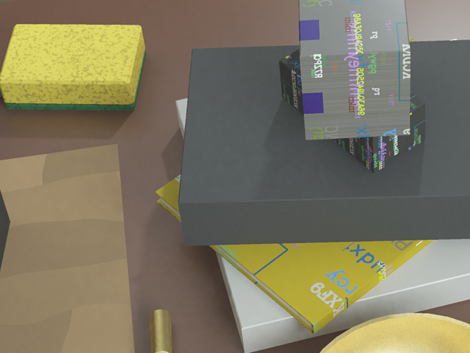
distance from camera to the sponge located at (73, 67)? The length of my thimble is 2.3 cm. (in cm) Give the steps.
Actual size ≈ 10.8 cm
Edges: (2, 66), (143, 68)
Size in pixels = √((143 - 2)² + (68 - 66)²) = 141 px
Focal length ≈ 1450 px
Depth = focal length × actual size / size in pixels = 1450 × 10.8 / 141 = 111.1 cm
